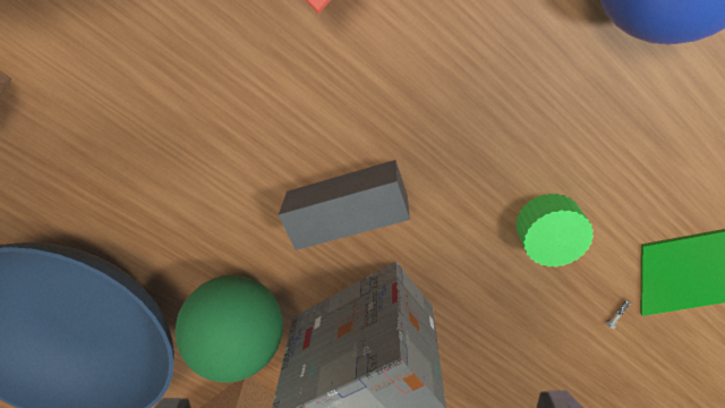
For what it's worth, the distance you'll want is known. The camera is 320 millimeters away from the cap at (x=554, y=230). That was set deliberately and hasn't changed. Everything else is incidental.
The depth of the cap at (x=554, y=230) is 320 millimeters.
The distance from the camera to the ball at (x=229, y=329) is 317 millimeters.
